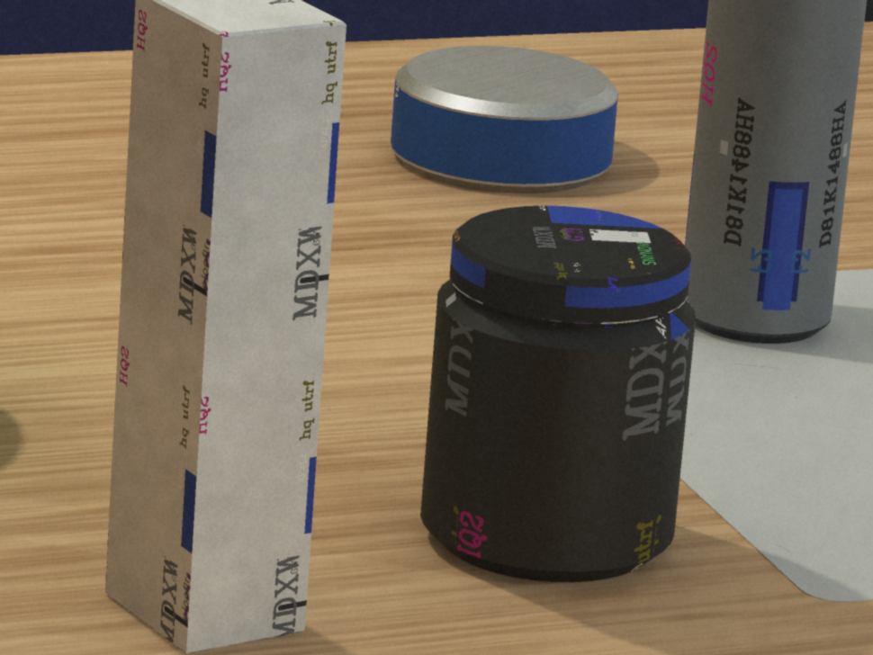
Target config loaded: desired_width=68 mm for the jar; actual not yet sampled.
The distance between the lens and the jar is 1245 mm.
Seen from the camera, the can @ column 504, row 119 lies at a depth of 1607 mm.
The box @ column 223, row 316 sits 1170 mm from the camera.
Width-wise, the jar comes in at 76 mm.
